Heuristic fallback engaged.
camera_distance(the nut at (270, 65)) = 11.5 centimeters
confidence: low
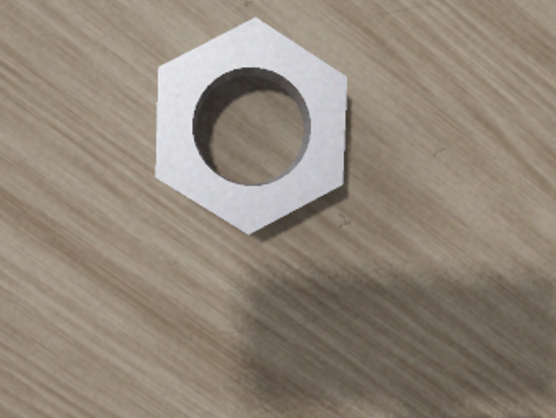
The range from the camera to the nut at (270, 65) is 19 centimeters.
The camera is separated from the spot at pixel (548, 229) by 21.6 centimeters.
